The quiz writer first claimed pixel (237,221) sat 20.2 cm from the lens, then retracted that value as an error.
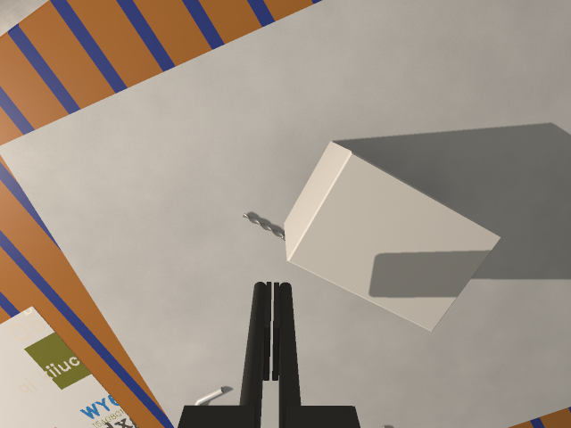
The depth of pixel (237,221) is 22.2 cm.
